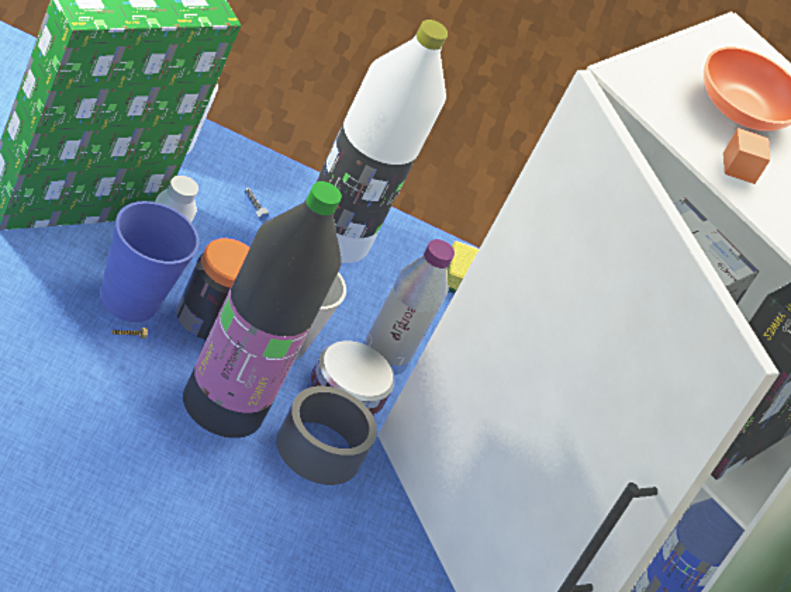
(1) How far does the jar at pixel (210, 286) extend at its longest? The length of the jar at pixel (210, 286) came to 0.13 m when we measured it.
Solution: Using the given value, 0.13 m.
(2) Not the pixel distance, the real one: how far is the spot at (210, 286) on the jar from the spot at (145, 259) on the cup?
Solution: 0.1 m
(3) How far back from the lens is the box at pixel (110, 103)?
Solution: The depth is 3.26 m.
